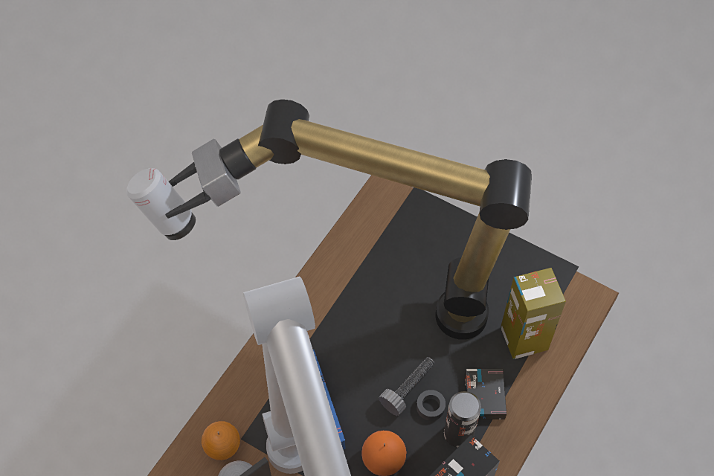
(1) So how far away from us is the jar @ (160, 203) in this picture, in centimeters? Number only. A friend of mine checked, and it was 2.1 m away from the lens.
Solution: 210
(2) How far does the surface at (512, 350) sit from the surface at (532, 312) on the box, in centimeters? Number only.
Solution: 20
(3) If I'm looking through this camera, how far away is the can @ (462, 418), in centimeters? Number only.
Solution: 208
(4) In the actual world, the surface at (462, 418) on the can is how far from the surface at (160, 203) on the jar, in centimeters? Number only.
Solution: 73
